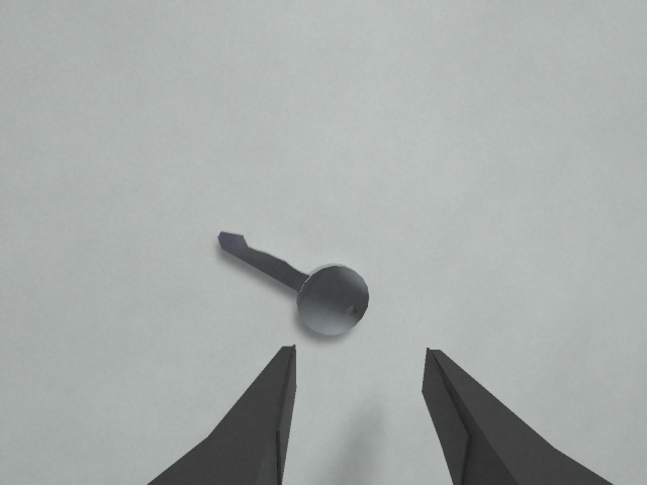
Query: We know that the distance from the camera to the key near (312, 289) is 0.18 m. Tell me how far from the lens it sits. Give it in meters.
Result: 0.18 m
